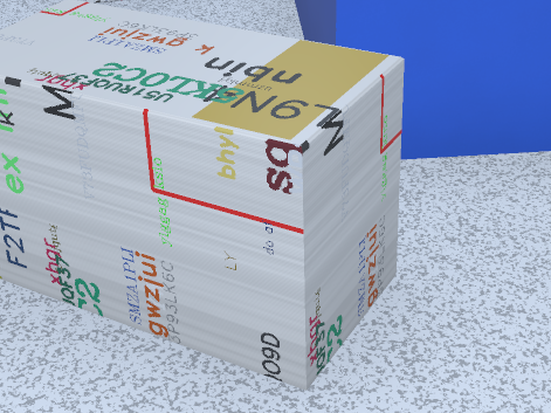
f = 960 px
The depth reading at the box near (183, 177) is 25.1 cm.
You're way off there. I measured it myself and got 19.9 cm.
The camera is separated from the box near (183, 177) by 19.9 cm.
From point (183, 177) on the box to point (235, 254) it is 2 cm.
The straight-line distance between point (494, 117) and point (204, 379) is 13.2 cm.
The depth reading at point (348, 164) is 20.1 cm.
